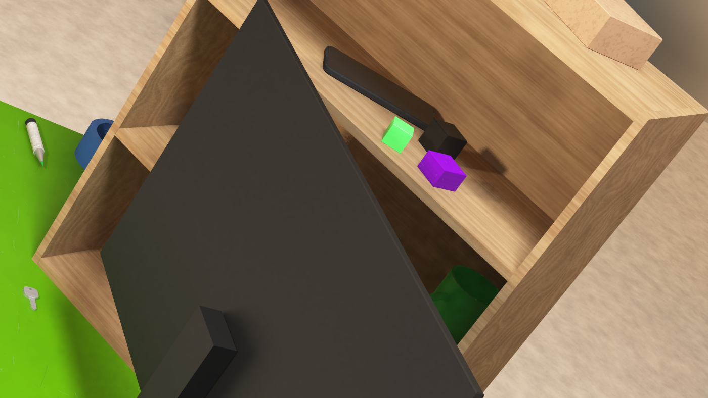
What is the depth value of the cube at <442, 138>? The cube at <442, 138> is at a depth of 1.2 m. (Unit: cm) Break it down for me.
Depth ≈ 120.0 cm (your figure)
No estimate is needed, so the answer is 120.0 cm.
